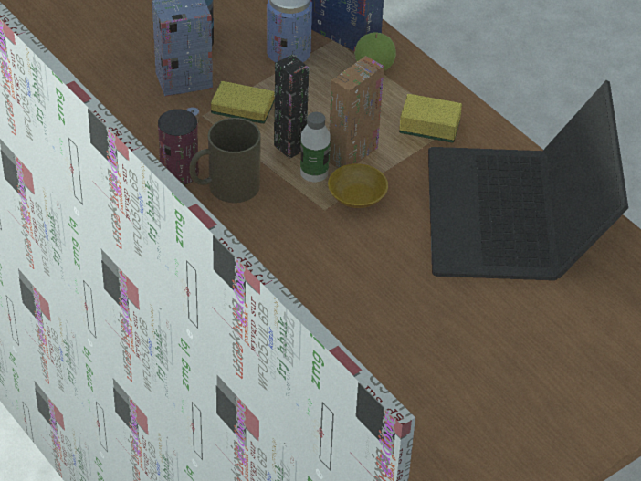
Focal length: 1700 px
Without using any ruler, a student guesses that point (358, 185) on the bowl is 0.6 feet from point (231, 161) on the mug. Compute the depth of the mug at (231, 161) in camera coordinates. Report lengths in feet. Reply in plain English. The range from the camera to the mug at (231, 161) is 9.2 feet.
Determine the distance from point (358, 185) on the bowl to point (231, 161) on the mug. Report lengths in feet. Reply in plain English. As the crow flies, point (358, 185) on the bowl to point (231, 161) on the mug is 0.8 feet.
